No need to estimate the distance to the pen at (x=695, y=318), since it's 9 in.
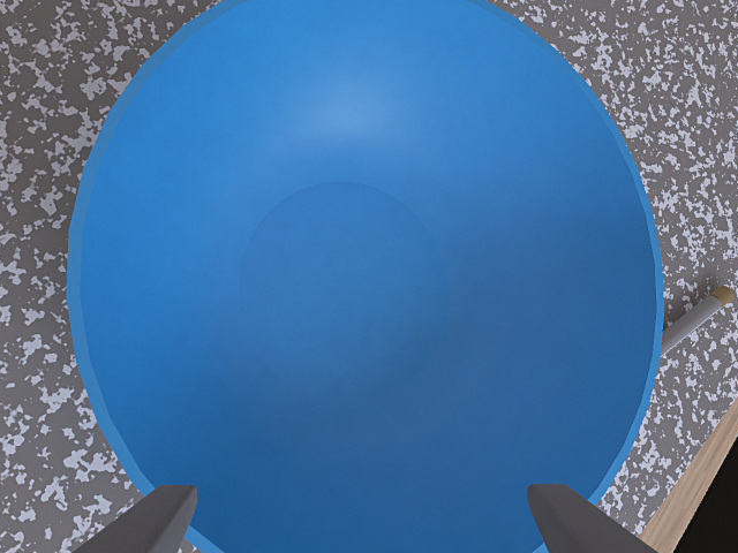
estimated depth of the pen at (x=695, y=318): 9 in
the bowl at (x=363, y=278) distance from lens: 8 in
